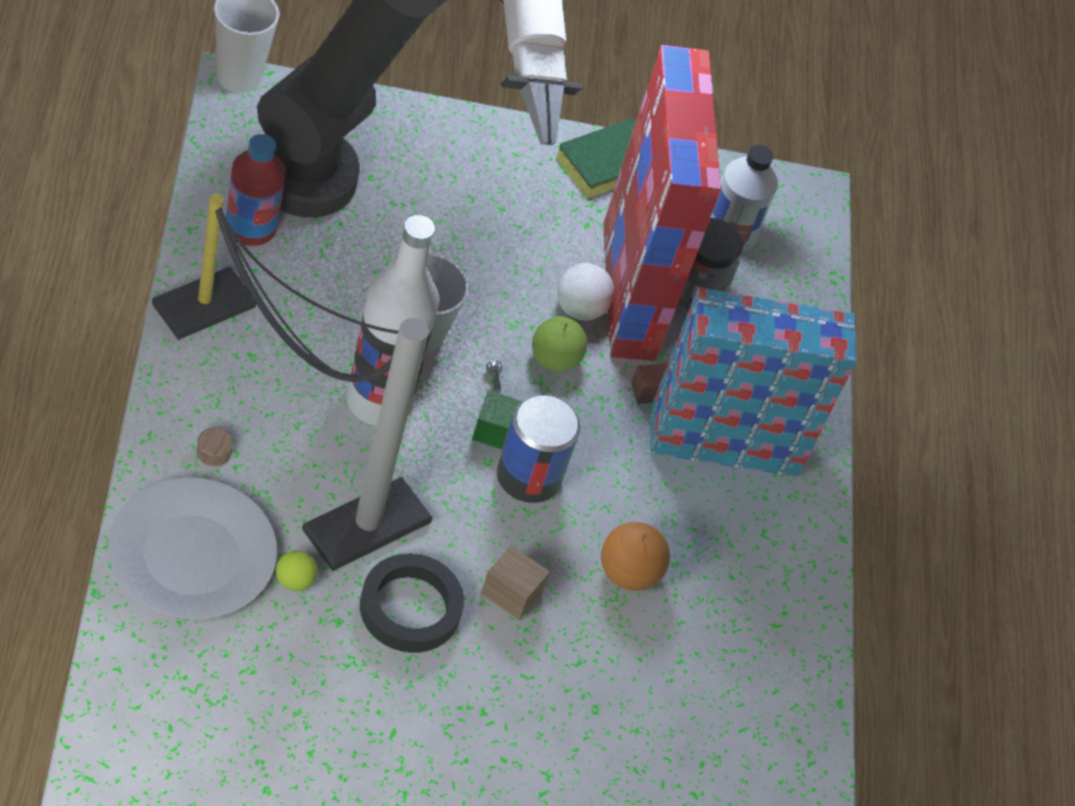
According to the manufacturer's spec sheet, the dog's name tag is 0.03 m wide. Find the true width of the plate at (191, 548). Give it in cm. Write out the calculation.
Depth ≈ 245.7 cm
Endpoints: (108, 548), (276, 548)
Apparent span = 276 - 108 = 168 px
Focal length ≈ 2350 px
True span = depth × apparent span / focal length = 245.7 × 168 / 2350 = 17.6 cm
